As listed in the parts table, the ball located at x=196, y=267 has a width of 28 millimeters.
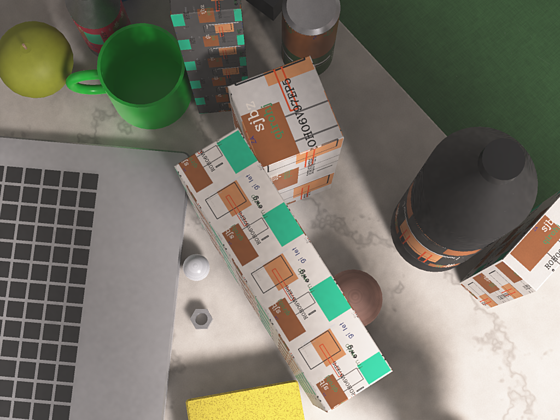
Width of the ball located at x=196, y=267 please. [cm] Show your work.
Physical span: about 2.8 cm (your figure)
No estimate is needed, so the answer is 2.8 cm.
